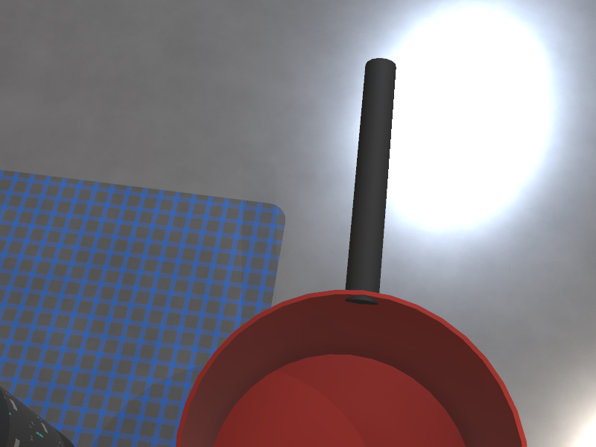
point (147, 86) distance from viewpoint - 26.8in
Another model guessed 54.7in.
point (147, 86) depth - 26.8in
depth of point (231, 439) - 20.6in
